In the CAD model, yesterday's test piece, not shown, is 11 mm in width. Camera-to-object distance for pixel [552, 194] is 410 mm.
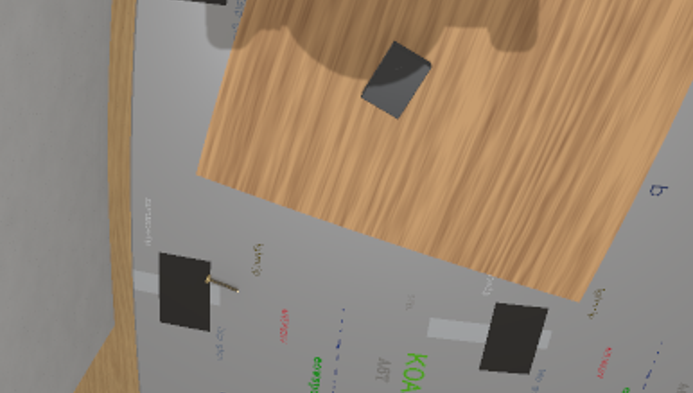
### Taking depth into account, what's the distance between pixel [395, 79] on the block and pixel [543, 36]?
86 mm

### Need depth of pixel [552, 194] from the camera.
410 mm

